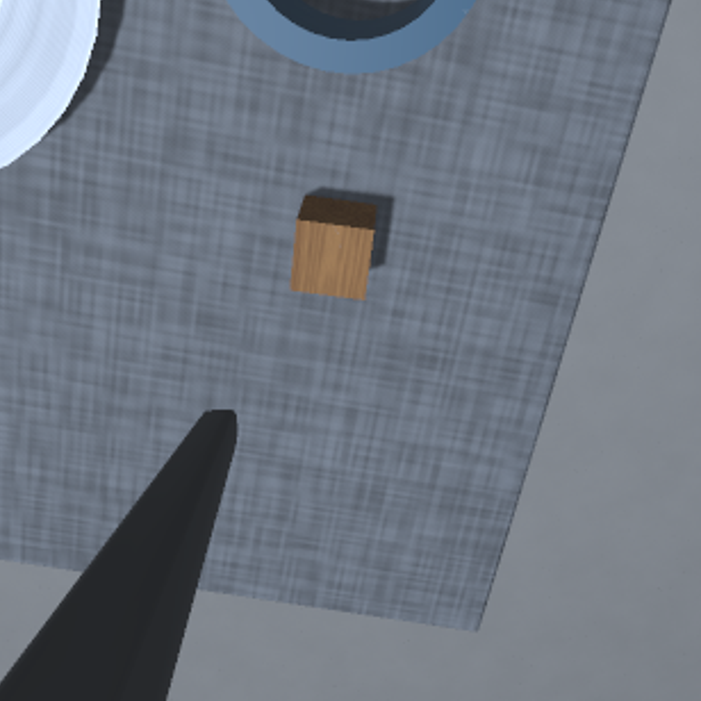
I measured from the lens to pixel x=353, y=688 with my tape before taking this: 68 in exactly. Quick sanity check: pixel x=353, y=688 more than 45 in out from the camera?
yes
